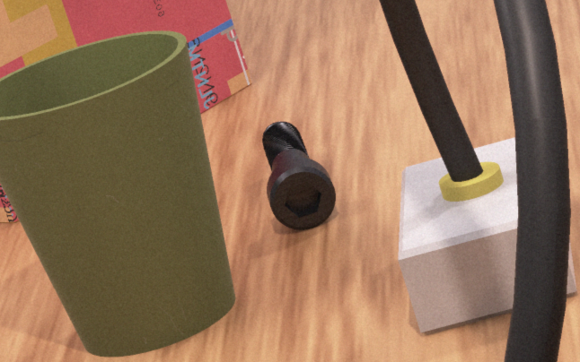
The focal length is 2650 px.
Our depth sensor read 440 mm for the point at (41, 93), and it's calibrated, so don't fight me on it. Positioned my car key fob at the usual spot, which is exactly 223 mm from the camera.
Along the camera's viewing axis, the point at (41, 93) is 440 mm out.
